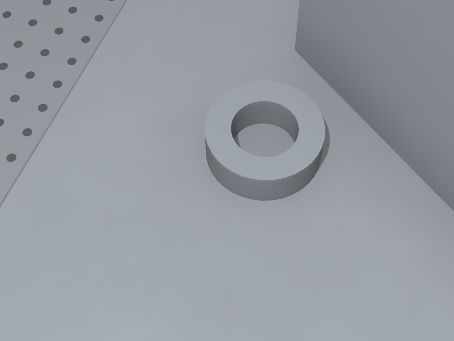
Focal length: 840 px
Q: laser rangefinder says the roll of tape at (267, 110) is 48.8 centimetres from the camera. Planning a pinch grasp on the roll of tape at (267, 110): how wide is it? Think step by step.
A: Depth = 48.8 cm (from the question)
Endpoints: (205, 140), (324, 140)
Apparent size = 324 - 205 = 119 px
Actual size = depth · apparent size / focal length = 48.8 · 119 / 840 = 6.9 cm
